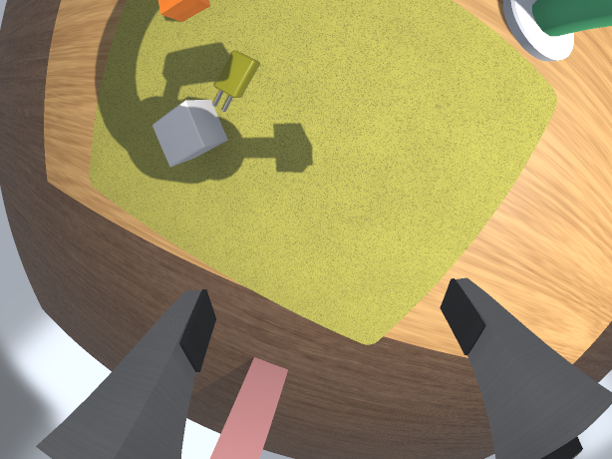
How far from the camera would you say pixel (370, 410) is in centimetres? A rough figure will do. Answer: ~183cm
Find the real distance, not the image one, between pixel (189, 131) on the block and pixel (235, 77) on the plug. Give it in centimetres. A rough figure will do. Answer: ~7cm
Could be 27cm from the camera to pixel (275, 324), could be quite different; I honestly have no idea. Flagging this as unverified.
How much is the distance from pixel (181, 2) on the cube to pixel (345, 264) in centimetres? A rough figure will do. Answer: ~34cm
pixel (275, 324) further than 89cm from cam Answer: yes
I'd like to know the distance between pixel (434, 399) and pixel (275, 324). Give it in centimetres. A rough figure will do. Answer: ~151cm
